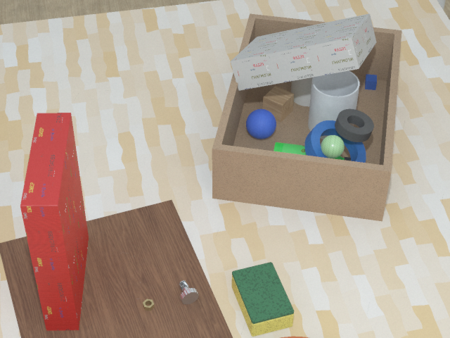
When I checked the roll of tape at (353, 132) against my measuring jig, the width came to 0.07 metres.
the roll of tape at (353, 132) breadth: 0.07 metres
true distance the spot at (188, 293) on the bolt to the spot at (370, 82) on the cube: 0.69 metres
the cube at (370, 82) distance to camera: 2 metres
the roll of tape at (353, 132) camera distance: 1.75 metres
